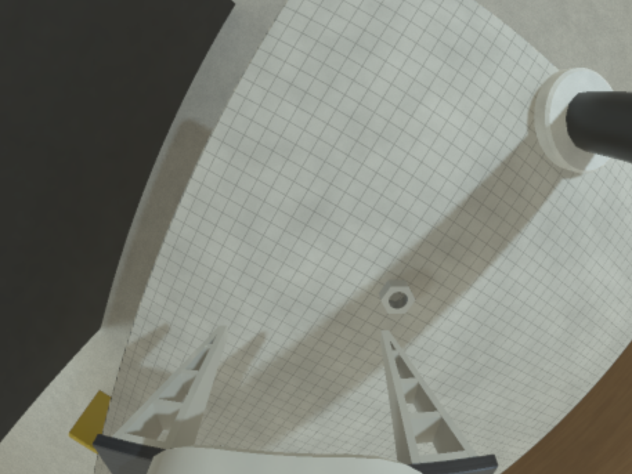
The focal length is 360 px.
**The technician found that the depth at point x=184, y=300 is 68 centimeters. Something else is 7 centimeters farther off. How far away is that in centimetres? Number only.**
75

